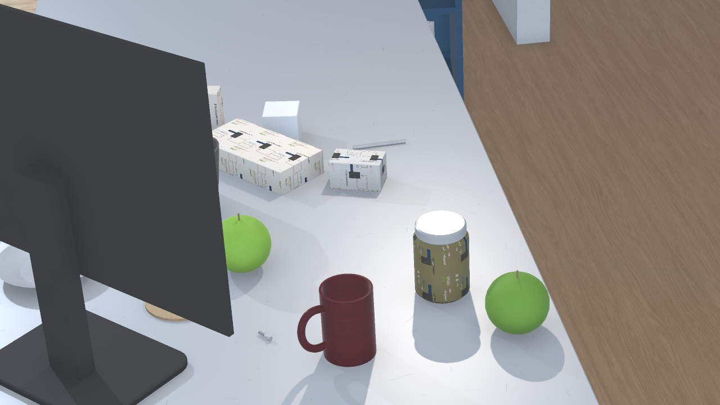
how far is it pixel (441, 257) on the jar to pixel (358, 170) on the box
0.34 metres

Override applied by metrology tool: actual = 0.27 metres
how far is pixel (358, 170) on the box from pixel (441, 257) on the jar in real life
0.27 metres

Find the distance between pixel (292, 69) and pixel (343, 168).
0.36 metres

